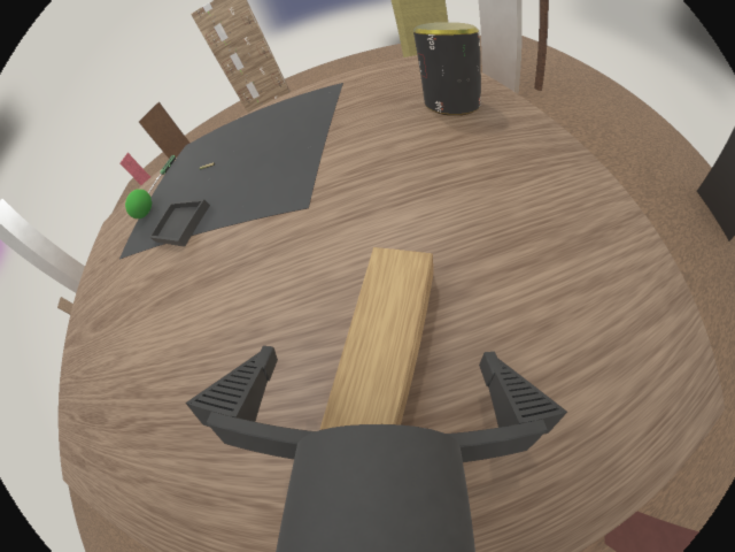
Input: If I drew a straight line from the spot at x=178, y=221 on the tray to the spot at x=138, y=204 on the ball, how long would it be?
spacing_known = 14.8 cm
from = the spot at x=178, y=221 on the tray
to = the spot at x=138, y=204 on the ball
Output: 14.8 cm
